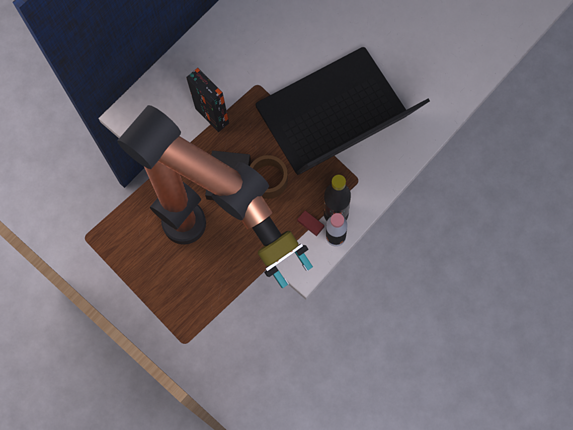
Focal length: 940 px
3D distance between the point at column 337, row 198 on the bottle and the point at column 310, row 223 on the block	0.5 ft.
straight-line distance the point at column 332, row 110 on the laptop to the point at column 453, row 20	1.3 ft.
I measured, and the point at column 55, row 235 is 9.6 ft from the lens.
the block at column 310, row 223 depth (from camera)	7.3 ft.
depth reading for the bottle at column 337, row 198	6.8 ft.
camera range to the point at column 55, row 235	9.6 ft.
